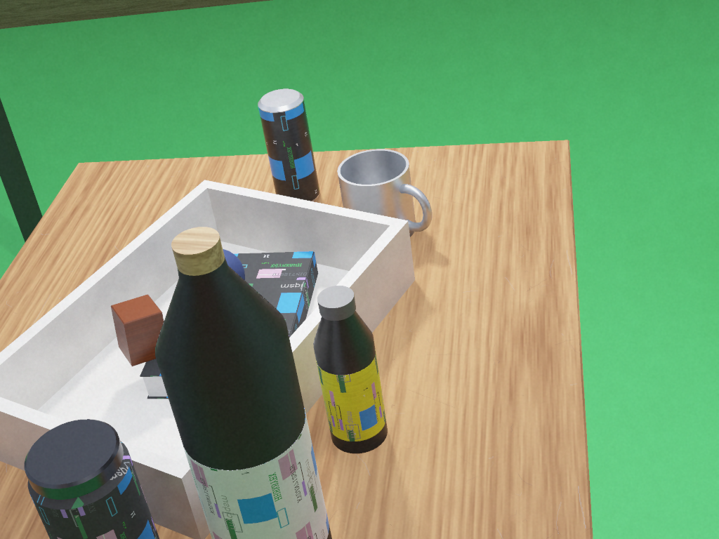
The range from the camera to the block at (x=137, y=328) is 0.981 metres.
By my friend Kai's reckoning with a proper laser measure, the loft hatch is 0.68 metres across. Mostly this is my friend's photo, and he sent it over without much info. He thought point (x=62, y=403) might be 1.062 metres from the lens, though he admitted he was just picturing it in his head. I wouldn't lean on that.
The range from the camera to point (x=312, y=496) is 0.756 metres.
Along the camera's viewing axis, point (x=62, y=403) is 1.018 metres out.
